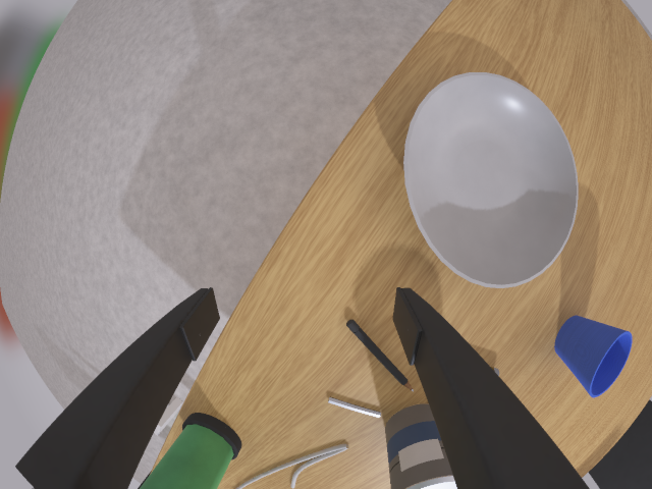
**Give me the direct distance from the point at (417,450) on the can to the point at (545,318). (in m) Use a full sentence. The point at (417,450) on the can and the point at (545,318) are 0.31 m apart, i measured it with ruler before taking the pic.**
The distance from the point at (417,450) on the can to the point at (545,318) is 0.31 m.

